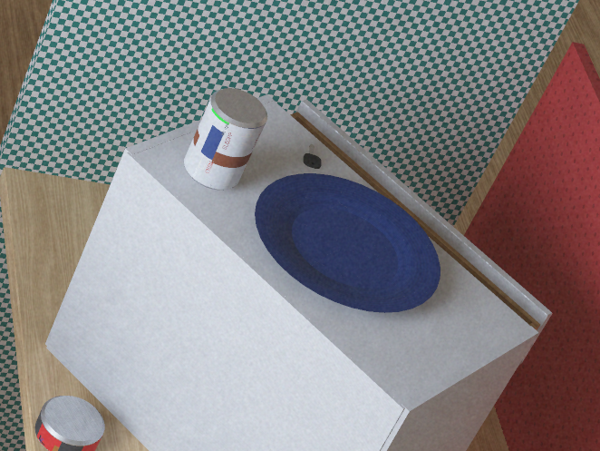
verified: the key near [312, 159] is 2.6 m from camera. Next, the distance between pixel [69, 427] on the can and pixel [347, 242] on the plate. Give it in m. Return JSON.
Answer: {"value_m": 0.4}
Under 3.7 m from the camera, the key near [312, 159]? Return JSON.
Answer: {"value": true}
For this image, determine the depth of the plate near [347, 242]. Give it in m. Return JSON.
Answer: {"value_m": 2.5}
